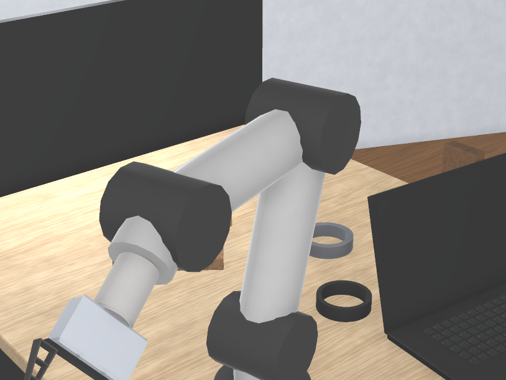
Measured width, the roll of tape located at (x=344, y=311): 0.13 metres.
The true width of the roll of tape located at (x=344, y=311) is 0.13 metres.
